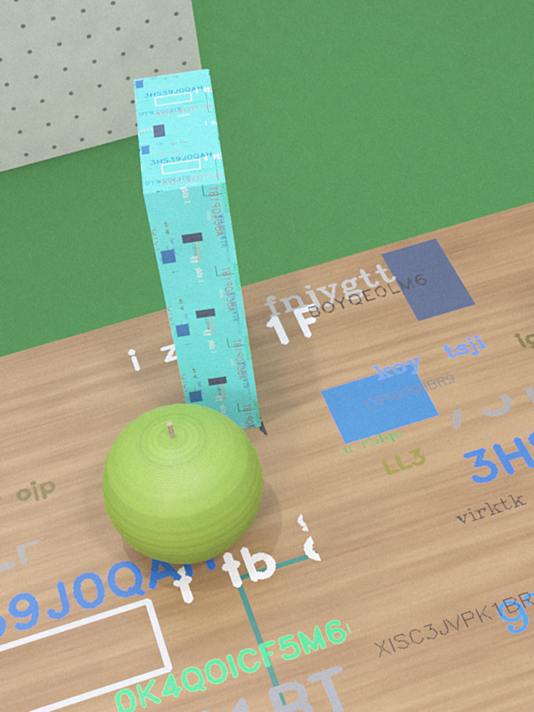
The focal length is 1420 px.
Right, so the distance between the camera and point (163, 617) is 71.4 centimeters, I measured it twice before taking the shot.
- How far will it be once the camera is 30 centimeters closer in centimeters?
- 41.4 centimeters
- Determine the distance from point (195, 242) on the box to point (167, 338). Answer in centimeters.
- 16.8 centimeters
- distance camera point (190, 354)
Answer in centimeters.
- 74.2 centimeters
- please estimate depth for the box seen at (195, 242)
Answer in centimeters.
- 68.4 centimeters
